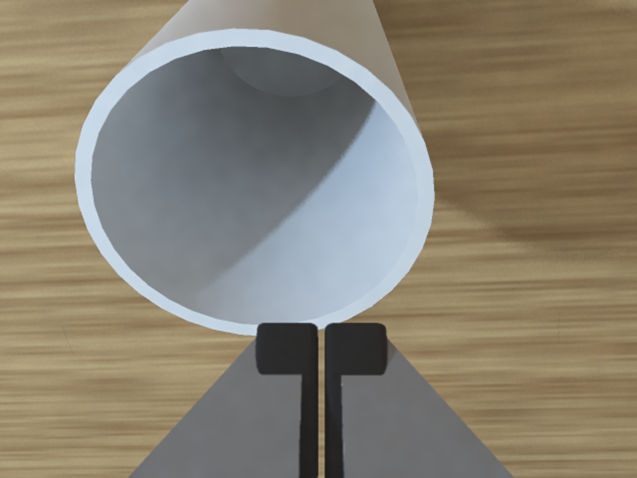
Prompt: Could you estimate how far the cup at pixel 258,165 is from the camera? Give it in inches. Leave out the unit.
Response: 8.3

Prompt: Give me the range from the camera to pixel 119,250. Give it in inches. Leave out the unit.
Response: 6.4

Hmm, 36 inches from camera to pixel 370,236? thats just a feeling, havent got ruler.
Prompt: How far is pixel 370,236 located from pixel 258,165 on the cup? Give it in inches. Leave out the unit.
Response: 1.9

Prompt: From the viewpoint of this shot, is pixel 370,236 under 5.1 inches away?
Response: no

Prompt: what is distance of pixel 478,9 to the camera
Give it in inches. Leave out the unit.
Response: 8.8

